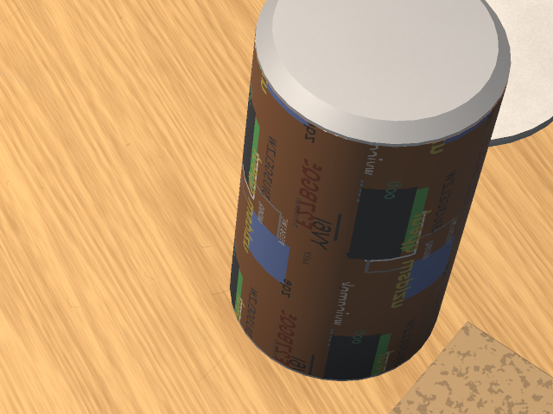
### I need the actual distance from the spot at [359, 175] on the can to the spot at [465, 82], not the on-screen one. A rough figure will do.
Approximately 0.04m.

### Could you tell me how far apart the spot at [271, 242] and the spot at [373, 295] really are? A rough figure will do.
Looks like 0.03m.

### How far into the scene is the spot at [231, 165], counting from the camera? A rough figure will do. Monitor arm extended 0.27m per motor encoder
Close to 0.53m.

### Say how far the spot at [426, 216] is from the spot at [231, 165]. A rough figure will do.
Estimated: 0.13m.

